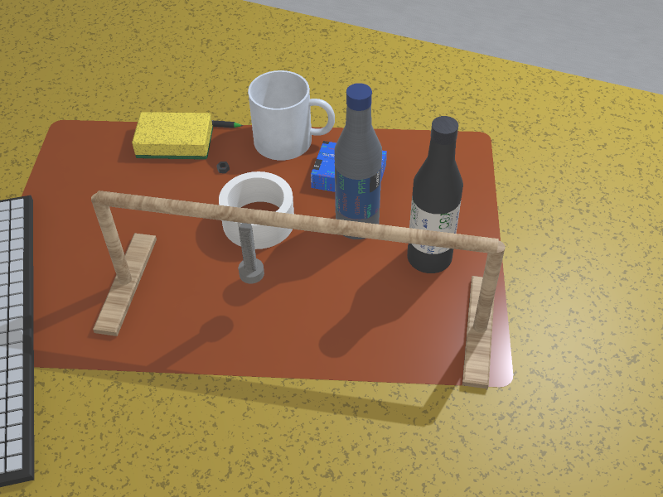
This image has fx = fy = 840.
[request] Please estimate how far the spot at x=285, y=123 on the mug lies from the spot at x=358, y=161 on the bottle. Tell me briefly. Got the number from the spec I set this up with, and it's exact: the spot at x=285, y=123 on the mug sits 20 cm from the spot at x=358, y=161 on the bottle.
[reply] 20 cm
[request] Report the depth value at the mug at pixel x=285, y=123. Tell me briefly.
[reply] That's 119.9 cm.
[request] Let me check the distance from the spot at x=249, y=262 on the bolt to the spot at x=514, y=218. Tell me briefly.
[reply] Straight line: 39.4 cm.
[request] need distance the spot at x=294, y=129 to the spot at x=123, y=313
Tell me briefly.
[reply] Straight line: 36.2 cm.
